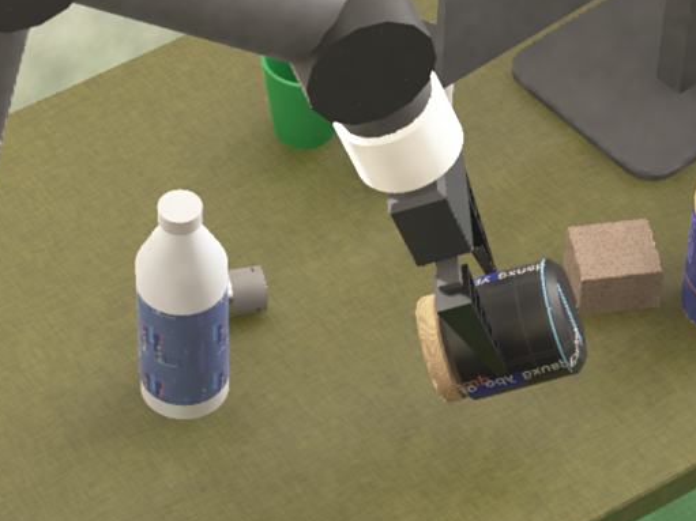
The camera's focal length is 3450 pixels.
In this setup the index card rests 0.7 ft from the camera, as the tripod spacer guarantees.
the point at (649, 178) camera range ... 8.5 ft.
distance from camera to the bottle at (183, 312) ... 7.7 ft.
